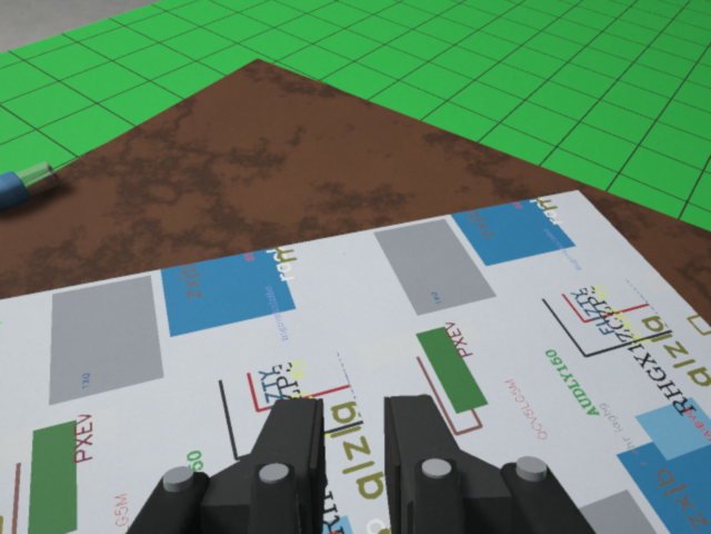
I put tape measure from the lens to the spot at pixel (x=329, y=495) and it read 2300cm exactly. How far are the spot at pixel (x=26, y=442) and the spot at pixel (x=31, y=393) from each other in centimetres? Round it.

2cm

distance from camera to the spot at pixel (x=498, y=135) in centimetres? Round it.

33cm

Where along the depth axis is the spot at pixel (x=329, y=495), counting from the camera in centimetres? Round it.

I think there's been a mix-up: it looks like 17cm, not 2300cm.

